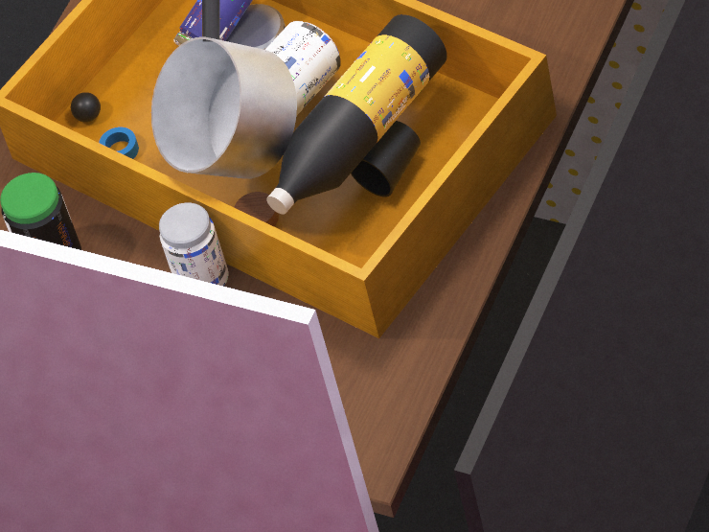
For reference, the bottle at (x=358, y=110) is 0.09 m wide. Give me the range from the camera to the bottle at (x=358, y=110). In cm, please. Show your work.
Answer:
Actual size = 9.0 cm (as stated)
Opposite edges: (324, 95), (377, 140)
Size in pixels = sqrt((377 - 324)^2 + (140 - 95)^2) = 70 px
Focal length ≈ 3140 px
Depth = focal length * actual size / size in pixels = 3140 * 9.0 / 70 = 403.7 cm
